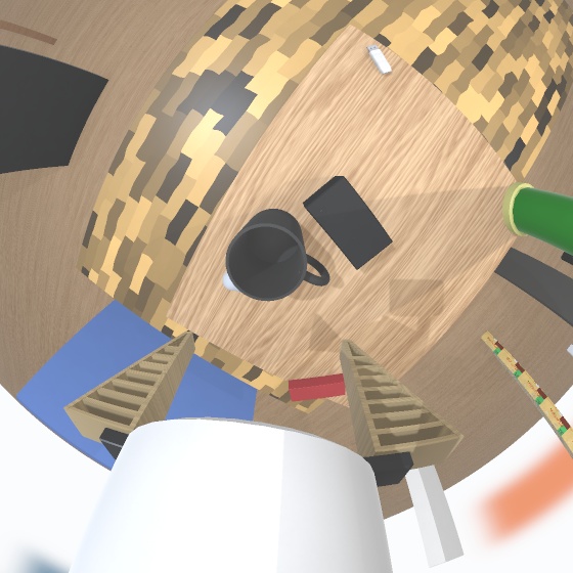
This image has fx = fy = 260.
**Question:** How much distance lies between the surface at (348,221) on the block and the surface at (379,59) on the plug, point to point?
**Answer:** Around 227 mm.

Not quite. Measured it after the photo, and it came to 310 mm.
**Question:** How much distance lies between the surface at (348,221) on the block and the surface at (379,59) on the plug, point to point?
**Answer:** 310 mm.

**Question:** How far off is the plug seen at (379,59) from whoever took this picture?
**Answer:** Around 313 mm.

